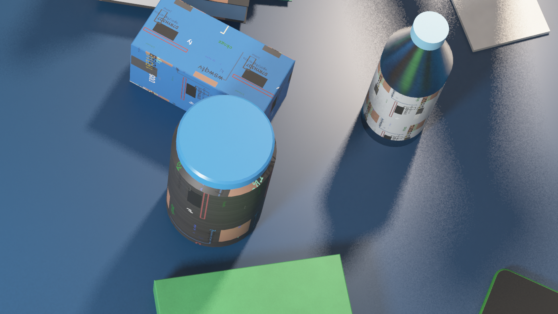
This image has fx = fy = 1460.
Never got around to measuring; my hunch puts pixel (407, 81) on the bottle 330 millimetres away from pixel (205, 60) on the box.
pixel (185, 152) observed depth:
1178 millimetres
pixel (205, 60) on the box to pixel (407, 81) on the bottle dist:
181 millimetres
